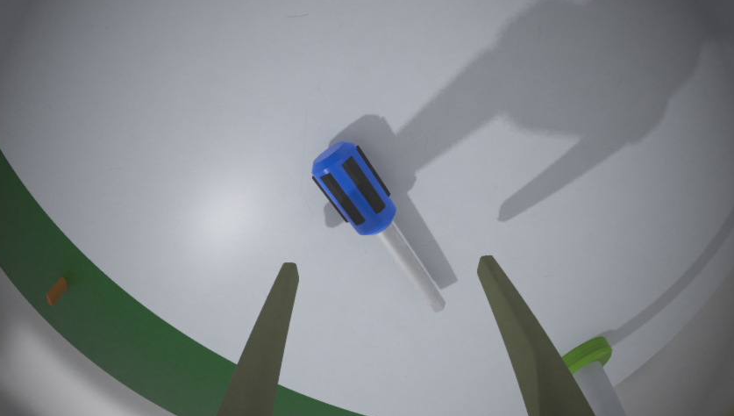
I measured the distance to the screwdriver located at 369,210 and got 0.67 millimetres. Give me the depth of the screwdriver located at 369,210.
I think there's been a mix-up: it looks like 117 millimetres, not 0.67 millimetres.

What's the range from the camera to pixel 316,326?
Around 185 millimetres.

